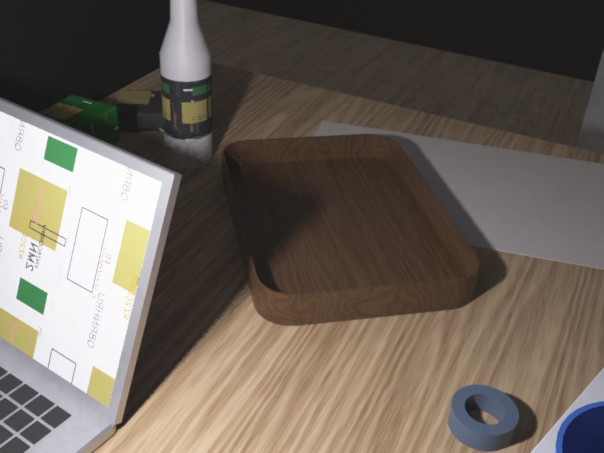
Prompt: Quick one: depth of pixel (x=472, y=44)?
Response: 3990mm

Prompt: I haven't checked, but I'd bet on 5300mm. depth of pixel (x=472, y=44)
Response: 3990mm

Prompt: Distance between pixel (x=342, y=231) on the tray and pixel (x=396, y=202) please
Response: 93mm

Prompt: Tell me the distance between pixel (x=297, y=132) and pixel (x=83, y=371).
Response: 533mm

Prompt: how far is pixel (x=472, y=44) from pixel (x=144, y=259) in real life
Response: 3738mm

